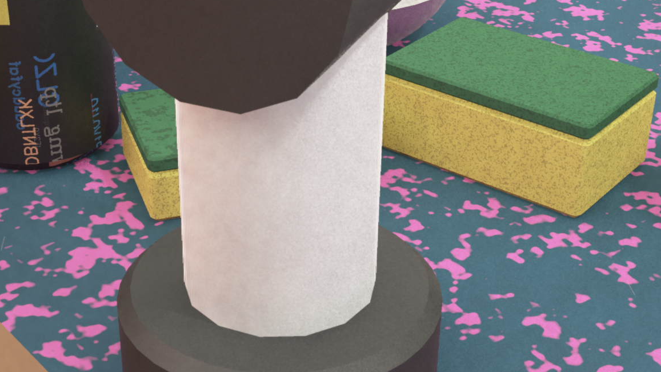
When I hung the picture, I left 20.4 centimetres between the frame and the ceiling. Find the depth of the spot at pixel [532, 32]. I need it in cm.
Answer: 59.5 centimetres
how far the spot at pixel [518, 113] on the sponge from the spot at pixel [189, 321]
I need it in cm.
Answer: 16.7 centimetres
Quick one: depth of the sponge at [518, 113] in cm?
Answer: 43.7 centimetres
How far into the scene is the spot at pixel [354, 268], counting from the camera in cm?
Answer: 32 centimetres
